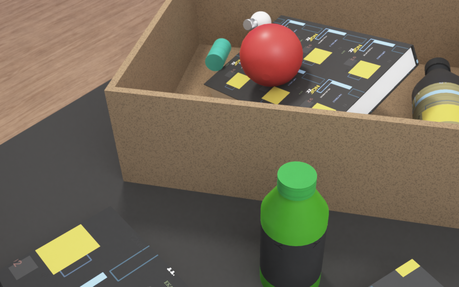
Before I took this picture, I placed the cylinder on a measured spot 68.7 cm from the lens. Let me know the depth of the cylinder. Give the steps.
Depth = 68.7 cm, as given
There's nothing to calculate: the depth is 68.7 cm.
